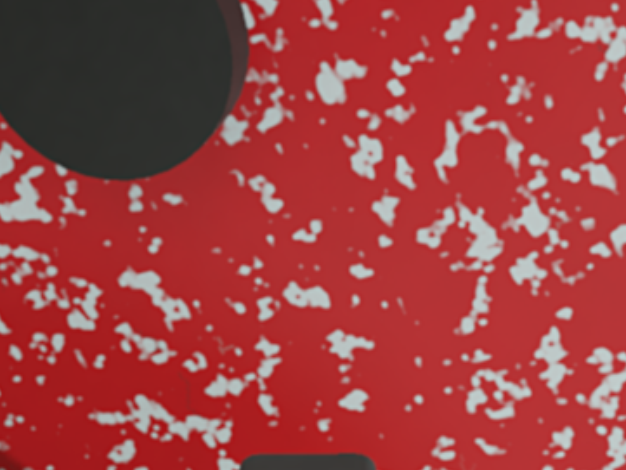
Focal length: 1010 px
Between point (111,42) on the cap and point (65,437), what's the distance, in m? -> 0.081 meters.
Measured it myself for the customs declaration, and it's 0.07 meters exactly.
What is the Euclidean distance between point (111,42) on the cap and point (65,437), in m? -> 0.07 meters.
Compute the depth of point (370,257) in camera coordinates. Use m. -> 0.147 meters.
